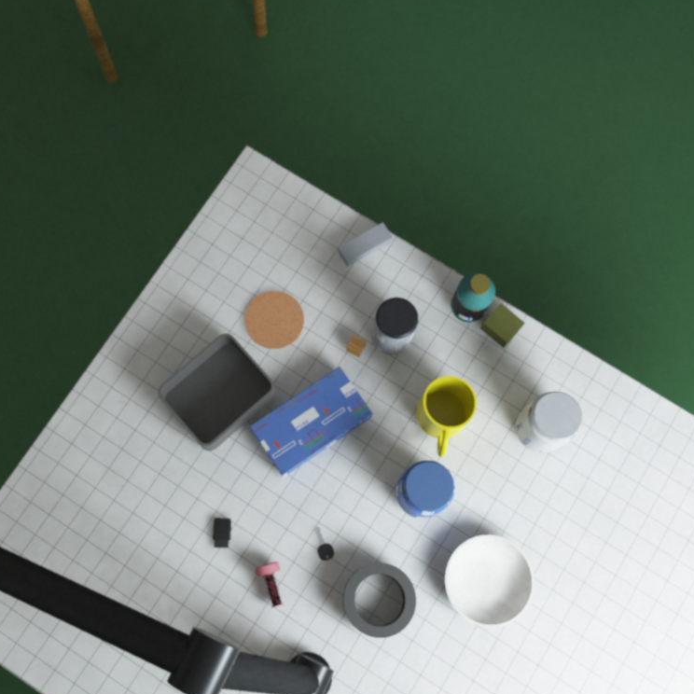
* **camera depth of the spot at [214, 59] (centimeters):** 250
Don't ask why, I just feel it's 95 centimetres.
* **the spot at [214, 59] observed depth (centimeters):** 250
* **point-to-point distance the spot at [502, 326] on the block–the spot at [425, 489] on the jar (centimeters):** 31
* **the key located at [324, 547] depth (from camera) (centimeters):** 163
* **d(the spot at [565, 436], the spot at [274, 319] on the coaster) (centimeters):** 50
